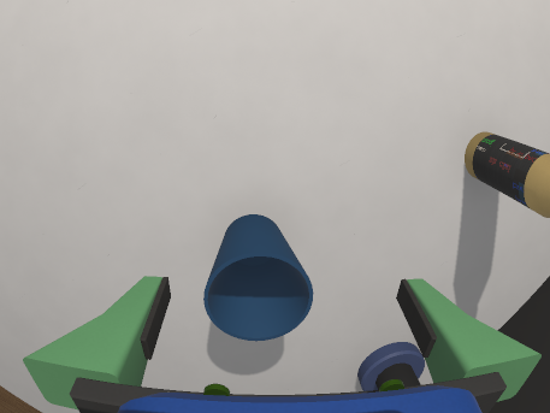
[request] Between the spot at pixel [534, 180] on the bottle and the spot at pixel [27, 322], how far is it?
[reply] That's roughly 550 mm.
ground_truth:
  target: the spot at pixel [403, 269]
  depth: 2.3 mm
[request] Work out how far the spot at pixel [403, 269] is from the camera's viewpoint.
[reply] 2.3 mm can't be right. It looks like about 369 mm.
